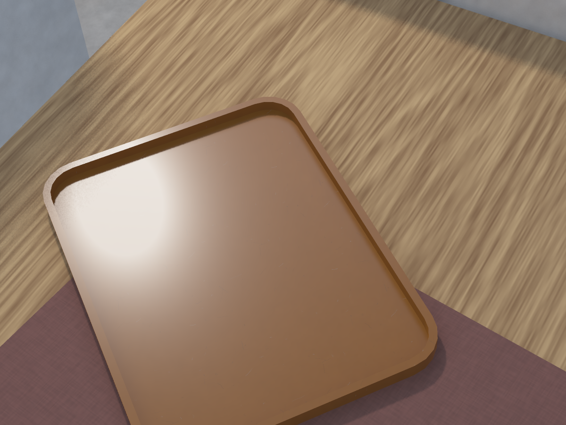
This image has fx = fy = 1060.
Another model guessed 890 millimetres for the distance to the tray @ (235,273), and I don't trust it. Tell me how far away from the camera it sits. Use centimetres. approximately 74.5 cm
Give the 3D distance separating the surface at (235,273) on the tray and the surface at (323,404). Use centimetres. approximately 12.5 cm
